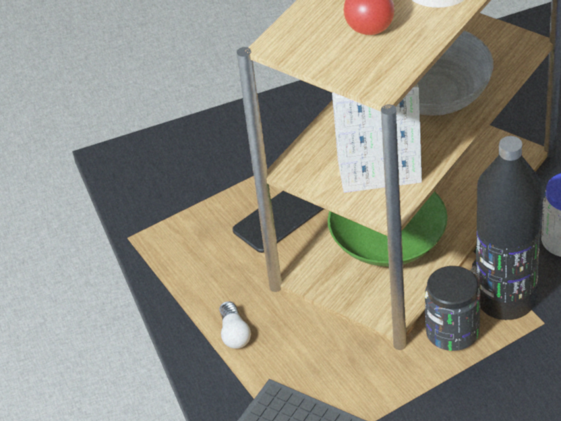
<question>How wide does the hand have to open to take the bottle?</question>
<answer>0.09 m</answer>
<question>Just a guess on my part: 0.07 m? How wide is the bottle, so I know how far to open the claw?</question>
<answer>0.09 m</answer>
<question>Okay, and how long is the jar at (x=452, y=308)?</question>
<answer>0.12 m</answer>
